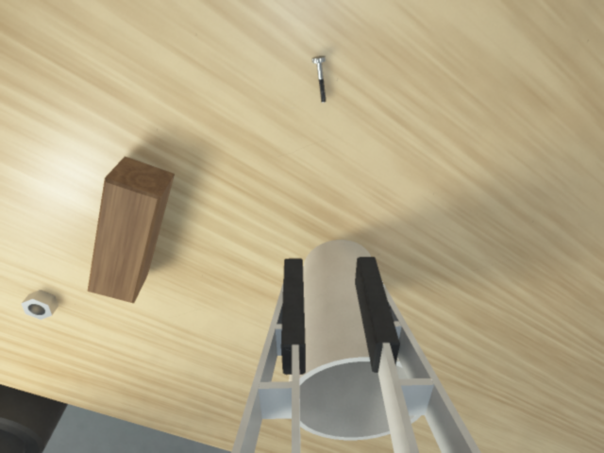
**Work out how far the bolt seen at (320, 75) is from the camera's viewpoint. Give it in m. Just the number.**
0.198

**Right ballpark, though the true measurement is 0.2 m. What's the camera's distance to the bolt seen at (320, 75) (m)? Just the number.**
0.2

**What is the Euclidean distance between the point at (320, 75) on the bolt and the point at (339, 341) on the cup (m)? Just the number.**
0.137

